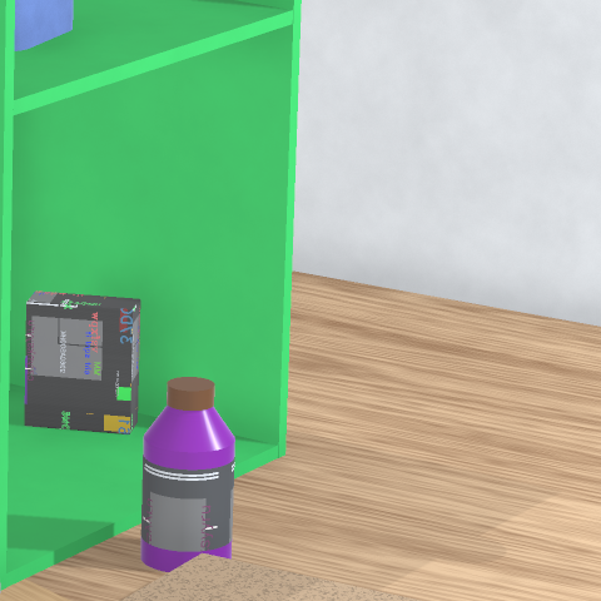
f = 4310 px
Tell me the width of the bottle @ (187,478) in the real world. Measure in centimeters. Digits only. 6
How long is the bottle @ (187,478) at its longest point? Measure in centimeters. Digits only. 12
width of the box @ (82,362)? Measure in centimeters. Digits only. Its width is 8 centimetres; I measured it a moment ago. 8
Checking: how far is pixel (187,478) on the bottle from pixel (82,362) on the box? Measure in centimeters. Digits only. 27
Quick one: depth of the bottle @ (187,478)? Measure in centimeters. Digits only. 277
